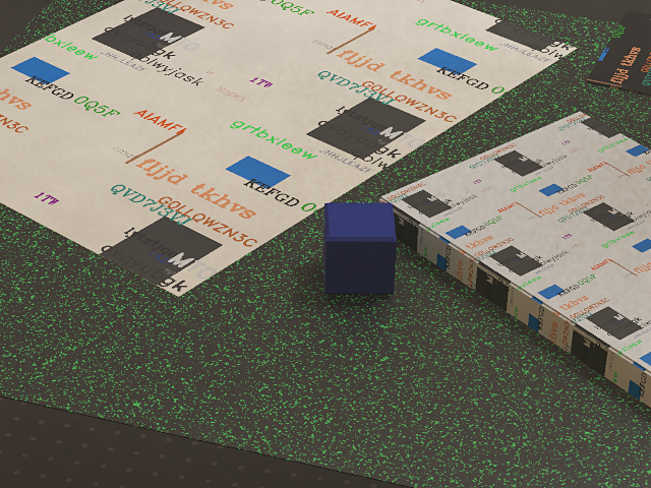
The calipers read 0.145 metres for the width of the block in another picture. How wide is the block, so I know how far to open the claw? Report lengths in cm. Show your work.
Depth ≈ 78.2 cm
Edges: (323, 248), (395, 248)
Apparent span = 395 - 323 = 72 px
Focal length ≈ 1910 px
Real span = depth × apparent span / focal length = 78.2 × 72 / 1910 = 2.9 cm
